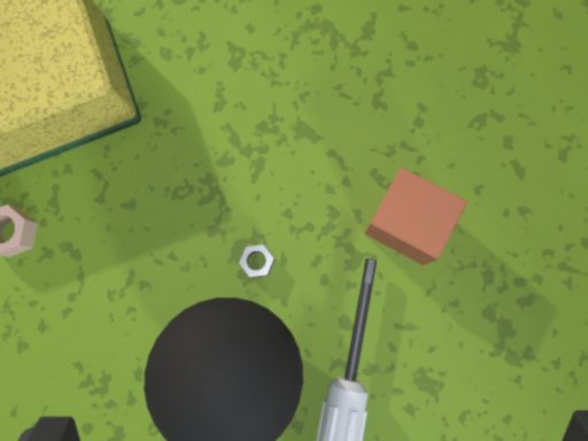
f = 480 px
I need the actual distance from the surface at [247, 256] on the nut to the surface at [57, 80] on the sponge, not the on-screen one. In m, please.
0.103 meters or so.

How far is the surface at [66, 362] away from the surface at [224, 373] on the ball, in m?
0.098 meters

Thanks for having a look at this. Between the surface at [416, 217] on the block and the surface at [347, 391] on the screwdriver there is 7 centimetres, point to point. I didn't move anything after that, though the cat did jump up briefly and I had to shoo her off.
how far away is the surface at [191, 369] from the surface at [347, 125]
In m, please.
It comes to 0.124 meters.

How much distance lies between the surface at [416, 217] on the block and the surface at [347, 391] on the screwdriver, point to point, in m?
The stated value is 0.07 meters.

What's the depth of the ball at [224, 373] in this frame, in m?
The camera is 0.146 meters from the ball at [224, 373].

